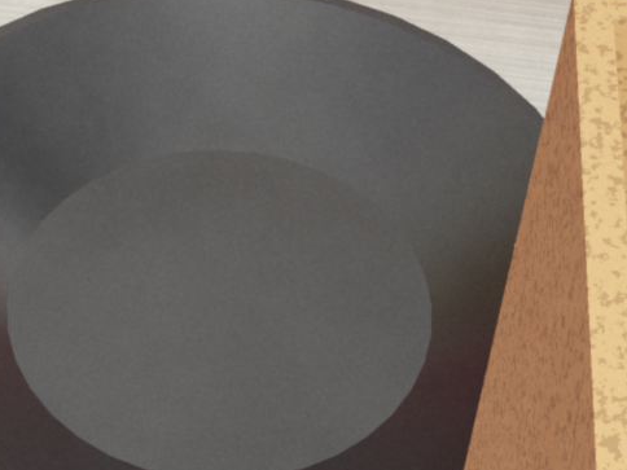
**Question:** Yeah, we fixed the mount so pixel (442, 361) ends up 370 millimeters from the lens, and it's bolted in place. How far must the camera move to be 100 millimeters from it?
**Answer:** 270 millimeters.

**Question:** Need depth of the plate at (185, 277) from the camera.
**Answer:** 383 millimeters.

